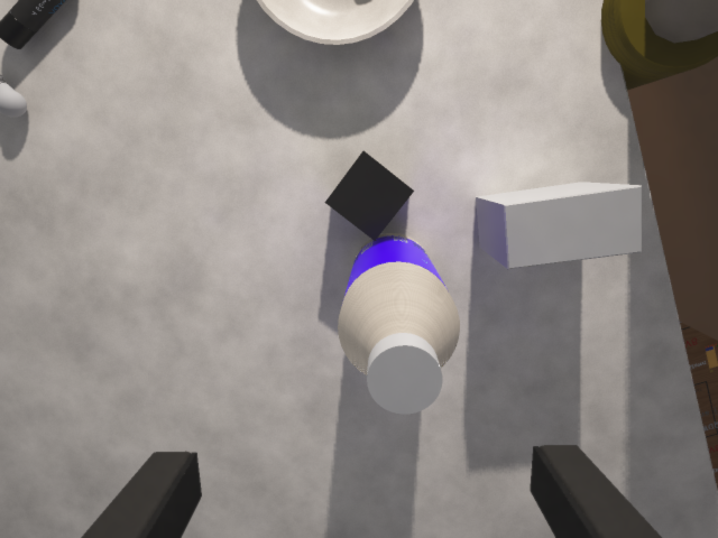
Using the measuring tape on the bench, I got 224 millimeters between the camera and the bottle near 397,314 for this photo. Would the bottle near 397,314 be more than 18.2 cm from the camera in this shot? yes
